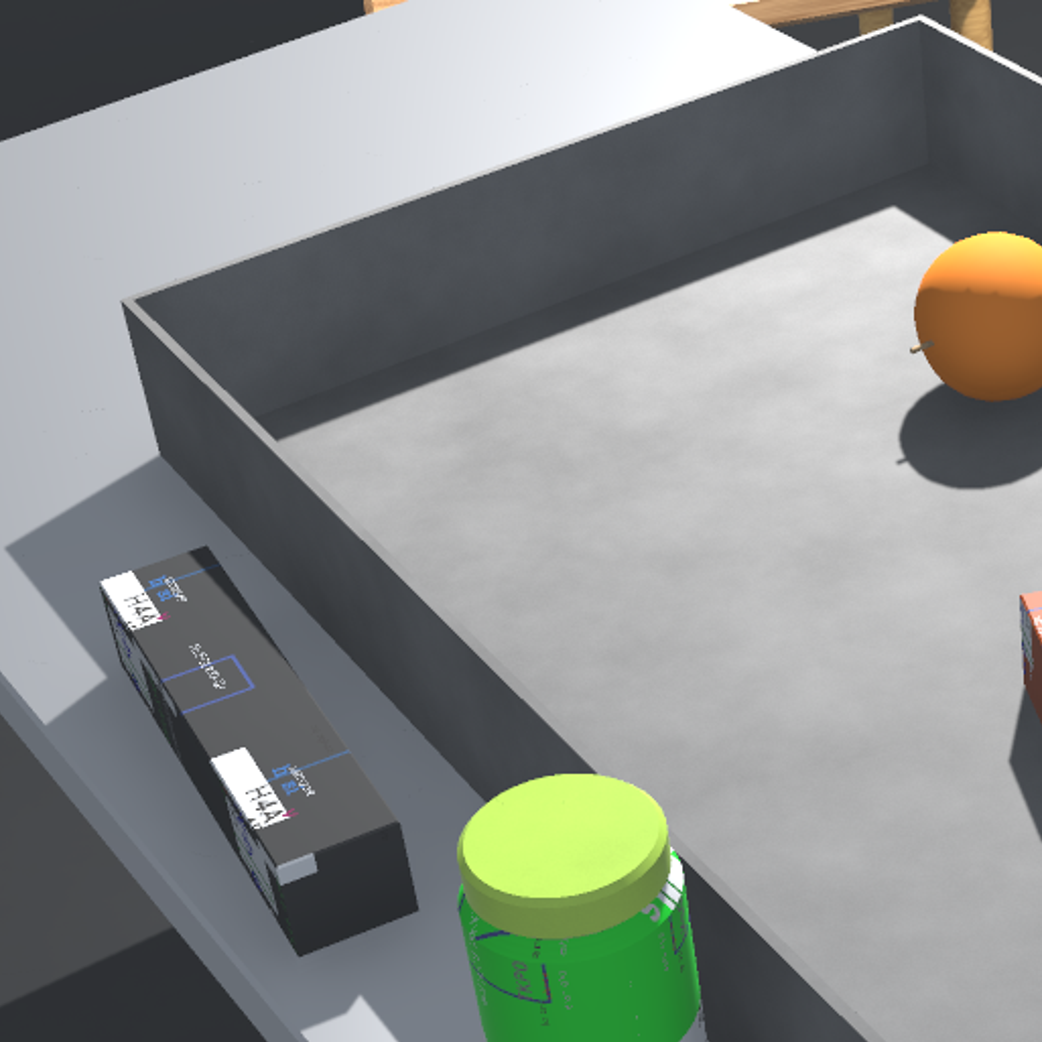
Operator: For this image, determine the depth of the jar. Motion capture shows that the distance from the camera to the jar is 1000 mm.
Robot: 1000 mm.
